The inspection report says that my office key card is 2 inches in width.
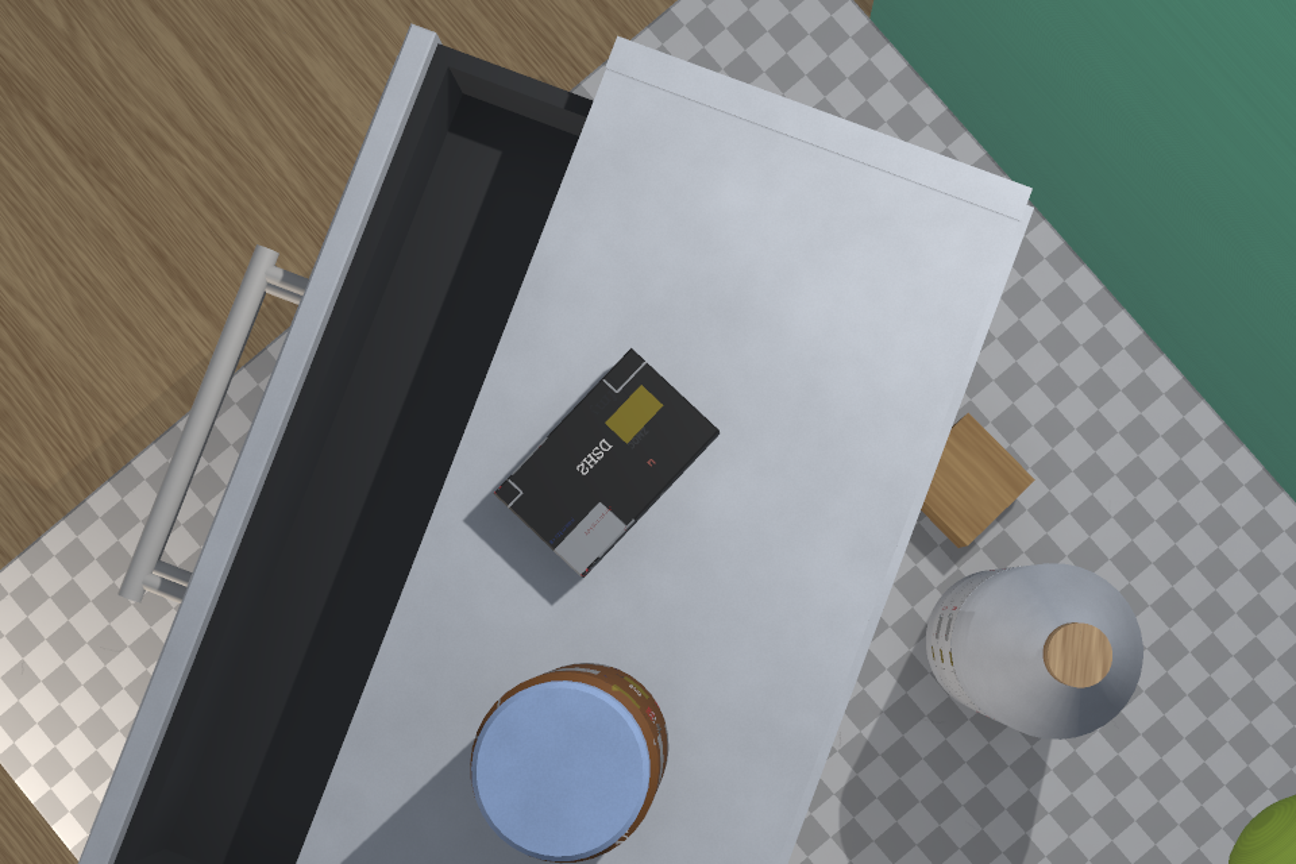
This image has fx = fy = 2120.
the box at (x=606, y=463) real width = 2 inches
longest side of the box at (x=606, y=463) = 3 inches
